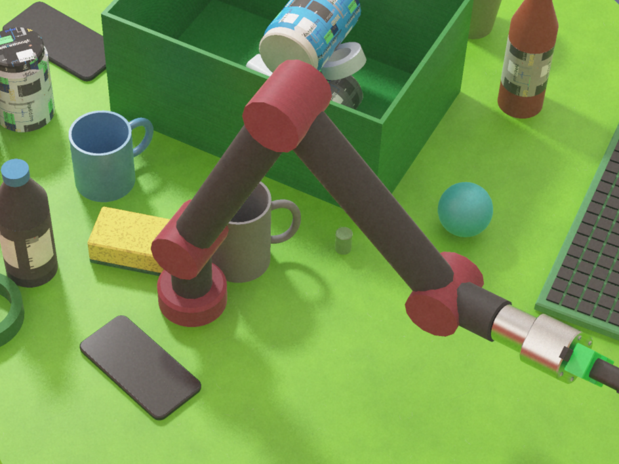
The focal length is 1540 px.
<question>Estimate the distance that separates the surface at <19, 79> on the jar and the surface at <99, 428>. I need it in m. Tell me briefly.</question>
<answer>That's roughly 0.47 m.</answer>
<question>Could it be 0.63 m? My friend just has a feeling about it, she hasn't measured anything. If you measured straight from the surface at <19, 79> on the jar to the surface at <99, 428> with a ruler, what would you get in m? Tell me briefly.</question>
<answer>Straight line: 0.47 m.</answer>
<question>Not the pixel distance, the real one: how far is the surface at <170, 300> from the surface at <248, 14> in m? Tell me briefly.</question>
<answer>Looks like 0.53 m.</answer>
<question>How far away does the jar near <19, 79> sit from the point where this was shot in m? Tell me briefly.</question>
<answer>About 1.89 m from the camera.</answer>
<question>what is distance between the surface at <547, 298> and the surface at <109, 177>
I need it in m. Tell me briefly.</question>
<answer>The distance is about 0.54 m.</answer>
